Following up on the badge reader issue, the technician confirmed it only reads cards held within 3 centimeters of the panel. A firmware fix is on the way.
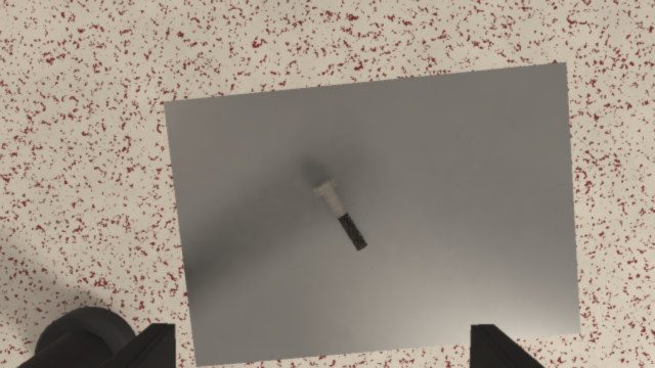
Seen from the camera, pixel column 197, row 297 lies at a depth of 40 centimeters.
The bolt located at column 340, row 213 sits 38 centimeters from the camera.
